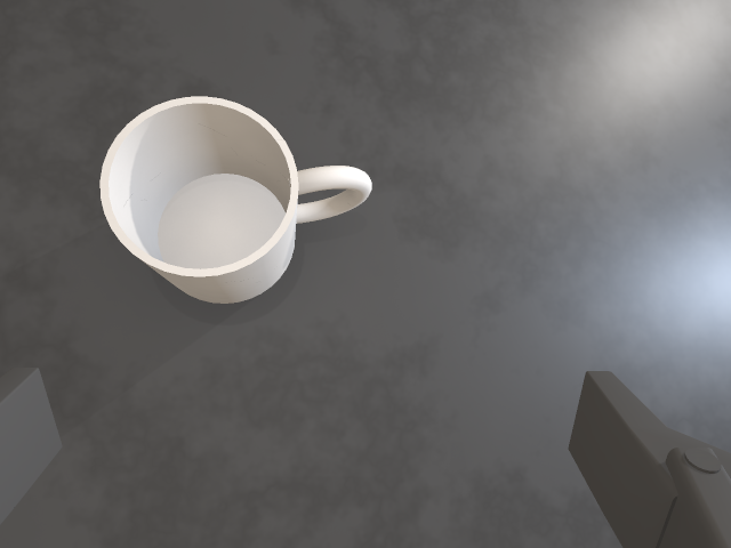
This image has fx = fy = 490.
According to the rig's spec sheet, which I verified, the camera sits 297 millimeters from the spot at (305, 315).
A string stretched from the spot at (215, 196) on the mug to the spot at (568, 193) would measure 240 millimeters.
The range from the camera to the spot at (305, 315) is 297 millimeters.
